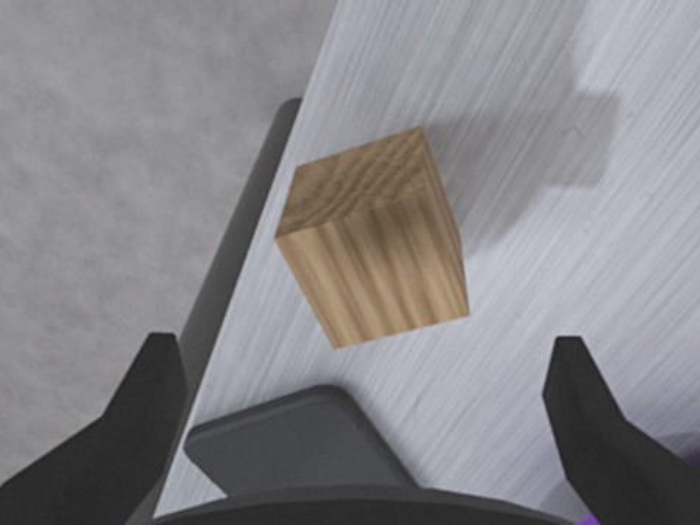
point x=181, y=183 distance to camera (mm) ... 1244
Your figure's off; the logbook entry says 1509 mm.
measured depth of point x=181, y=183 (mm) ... 1509
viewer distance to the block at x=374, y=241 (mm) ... 173
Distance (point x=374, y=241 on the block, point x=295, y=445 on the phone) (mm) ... 139
